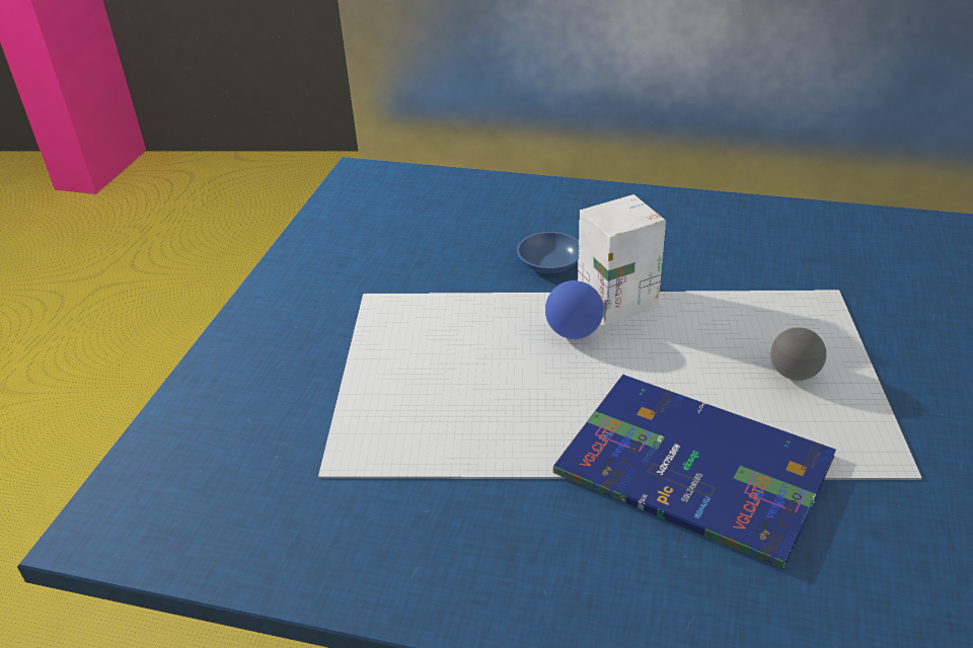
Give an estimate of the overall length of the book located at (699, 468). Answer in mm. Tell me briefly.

226 mm end to end.

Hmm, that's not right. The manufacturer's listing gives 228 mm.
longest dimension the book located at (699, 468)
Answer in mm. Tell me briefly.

228 mm.

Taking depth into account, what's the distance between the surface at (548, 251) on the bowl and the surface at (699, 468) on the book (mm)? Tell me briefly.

It comes to 420 mm.

